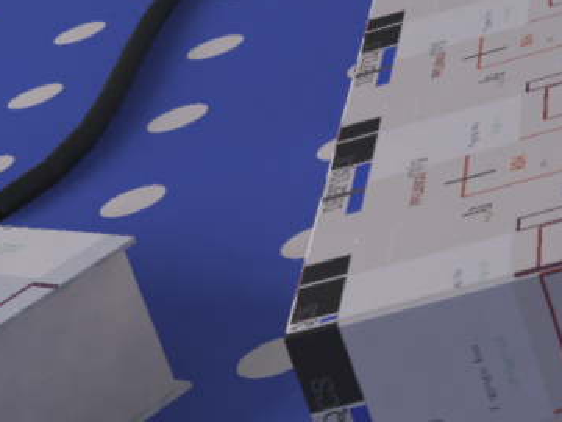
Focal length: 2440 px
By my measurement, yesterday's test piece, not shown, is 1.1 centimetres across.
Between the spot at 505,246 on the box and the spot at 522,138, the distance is 4.1 centimetres.
